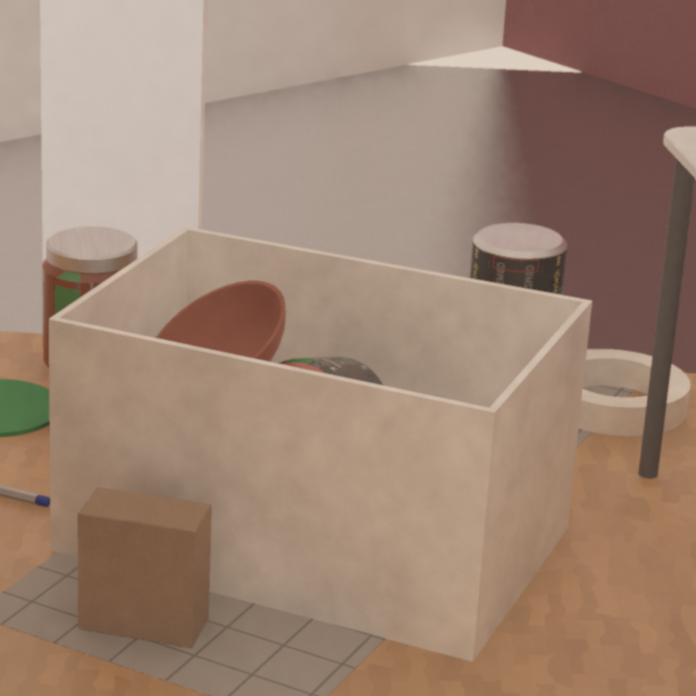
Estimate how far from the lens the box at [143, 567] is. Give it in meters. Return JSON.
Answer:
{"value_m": 1.3}
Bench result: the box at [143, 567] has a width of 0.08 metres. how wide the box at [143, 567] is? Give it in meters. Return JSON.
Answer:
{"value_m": 0.08}
